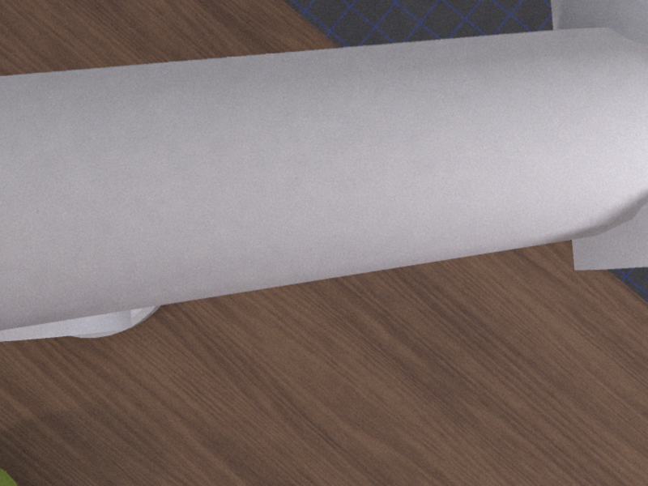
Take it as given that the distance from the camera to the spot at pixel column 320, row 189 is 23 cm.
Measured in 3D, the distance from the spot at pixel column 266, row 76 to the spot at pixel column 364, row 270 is 4.2 cm.
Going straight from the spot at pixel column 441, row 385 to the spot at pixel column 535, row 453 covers 4.9 cm.
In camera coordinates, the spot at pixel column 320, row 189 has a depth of 23 cm.
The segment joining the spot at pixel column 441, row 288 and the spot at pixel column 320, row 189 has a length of 36.2 cm.
